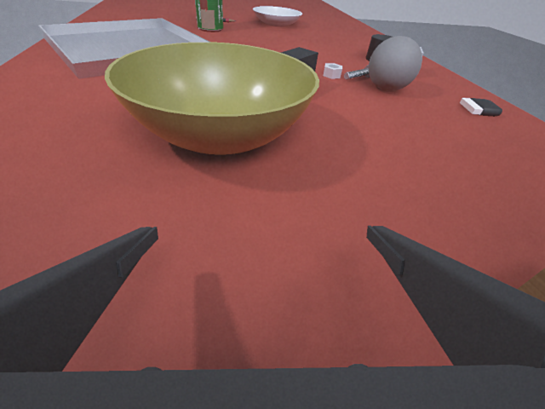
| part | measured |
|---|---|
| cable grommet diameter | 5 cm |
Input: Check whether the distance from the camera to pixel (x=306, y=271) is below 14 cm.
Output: No
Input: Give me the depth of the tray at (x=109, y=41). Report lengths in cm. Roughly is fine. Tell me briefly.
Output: Around 45 cm.
